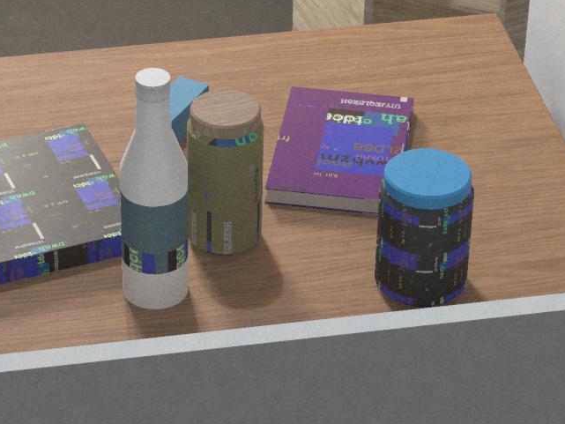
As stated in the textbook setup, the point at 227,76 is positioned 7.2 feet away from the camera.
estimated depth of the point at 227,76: 7.2 feet
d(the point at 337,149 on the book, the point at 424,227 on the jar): 0.7 feet
